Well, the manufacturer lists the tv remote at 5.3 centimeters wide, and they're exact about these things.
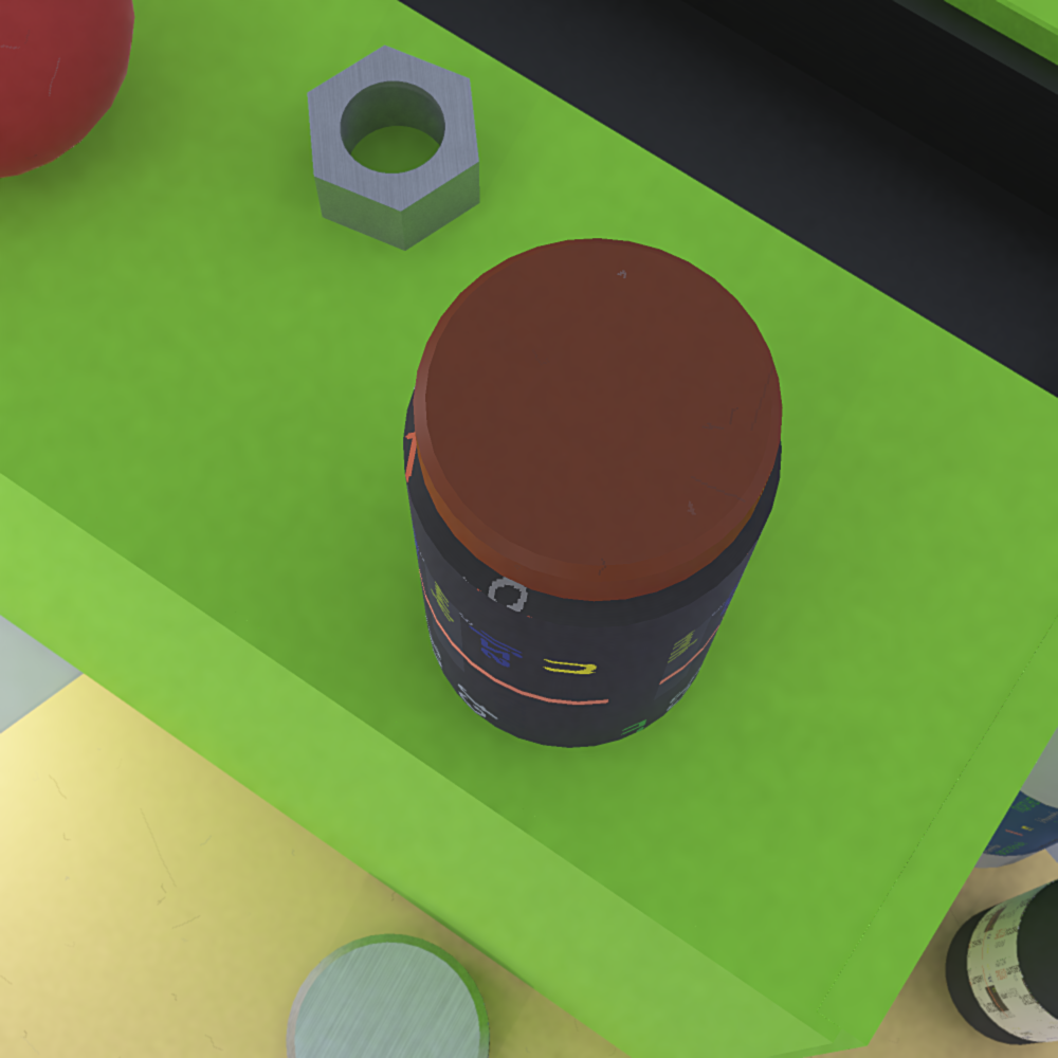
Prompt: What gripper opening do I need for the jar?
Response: 6.1 centimeters

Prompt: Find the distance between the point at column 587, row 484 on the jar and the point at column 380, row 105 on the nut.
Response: 18.6 centimeters

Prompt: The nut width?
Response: 3.8 centimeters

